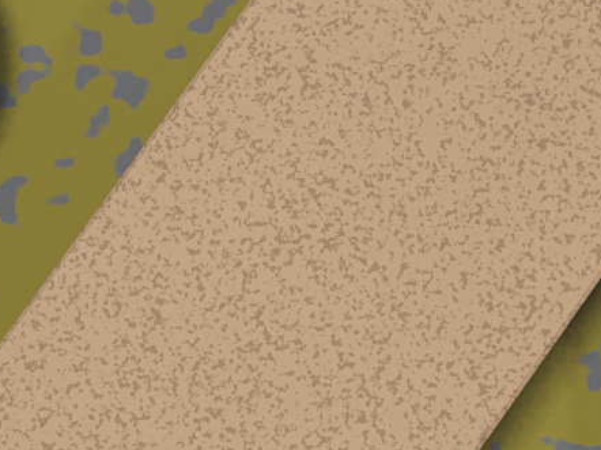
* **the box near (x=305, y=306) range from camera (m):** 0.301
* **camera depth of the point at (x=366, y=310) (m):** 0.301
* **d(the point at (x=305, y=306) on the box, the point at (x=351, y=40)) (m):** 0.043
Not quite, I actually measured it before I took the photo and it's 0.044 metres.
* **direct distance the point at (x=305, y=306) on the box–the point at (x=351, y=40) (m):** 0.044
